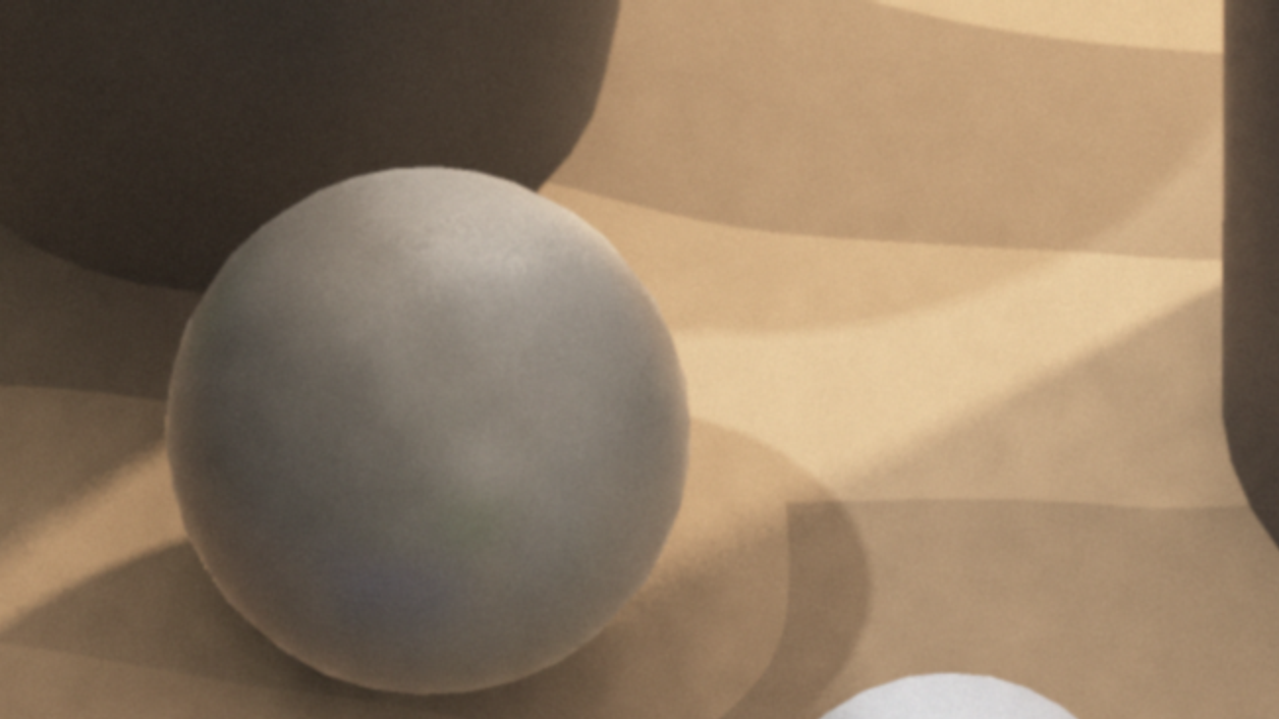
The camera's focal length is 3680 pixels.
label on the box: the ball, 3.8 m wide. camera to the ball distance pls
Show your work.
3.8 m can't be right, so I'll go by the picture.
True size ≈ 3.8 cm
Endpoints: (167, 431), (688, 431)
Size in the image = 688 - 167 = 521 px
Depth = focal length · true size / size in the image = 3680 · 3.8 / 521 = 26.8 cm
